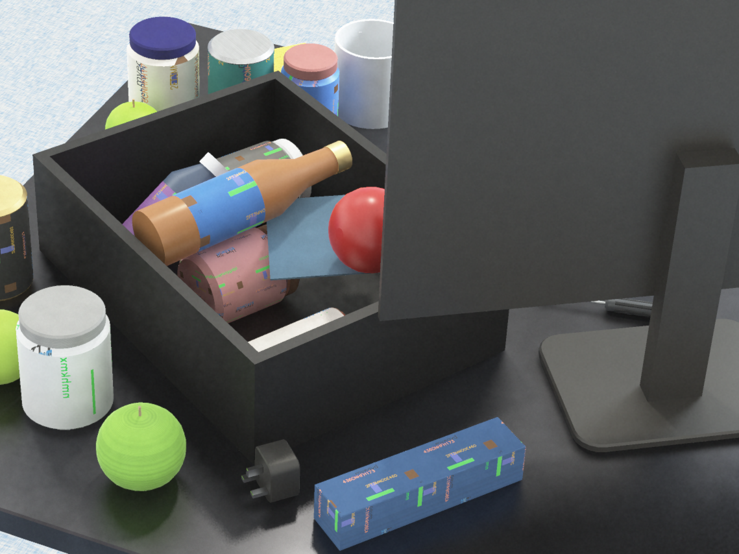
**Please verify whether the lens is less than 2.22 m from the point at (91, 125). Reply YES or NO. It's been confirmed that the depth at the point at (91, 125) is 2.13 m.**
YES

